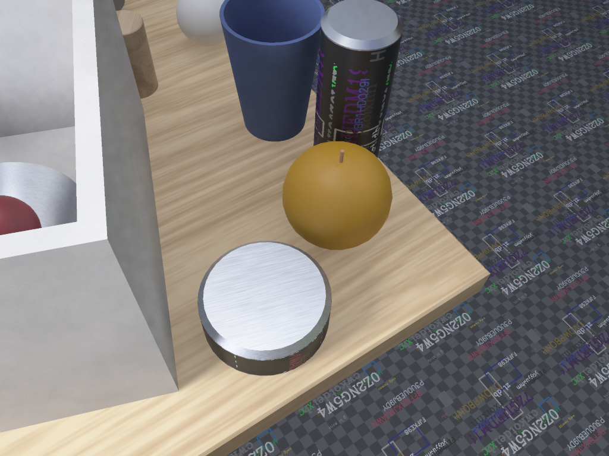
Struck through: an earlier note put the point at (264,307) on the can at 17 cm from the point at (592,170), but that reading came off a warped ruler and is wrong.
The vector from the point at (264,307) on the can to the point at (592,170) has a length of 140 cm.
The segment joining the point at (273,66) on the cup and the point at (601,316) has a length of 111.9 cm.
